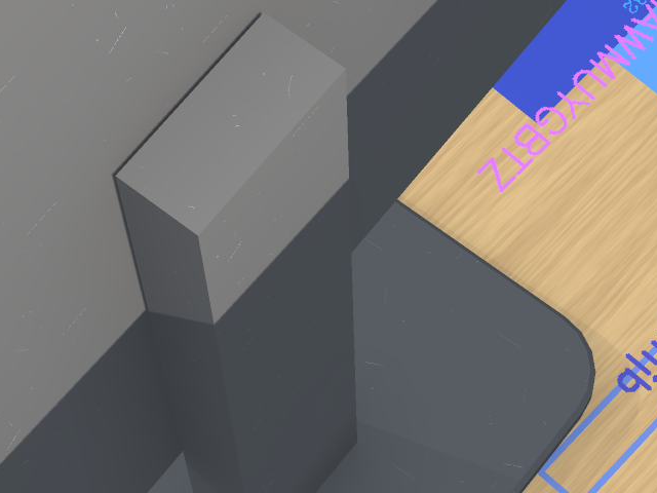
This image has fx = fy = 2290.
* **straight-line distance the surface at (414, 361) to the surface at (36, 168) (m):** 0.323
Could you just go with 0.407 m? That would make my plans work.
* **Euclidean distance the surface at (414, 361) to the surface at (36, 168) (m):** 0.323
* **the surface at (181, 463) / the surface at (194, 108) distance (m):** 0.271
